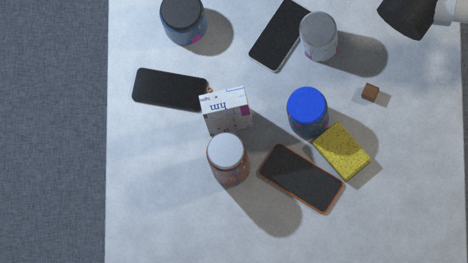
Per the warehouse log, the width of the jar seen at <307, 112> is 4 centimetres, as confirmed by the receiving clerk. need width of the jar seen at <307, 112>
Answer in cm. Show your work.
Actual size = 4.0 cm, as given
So the width is 4.0 cm.
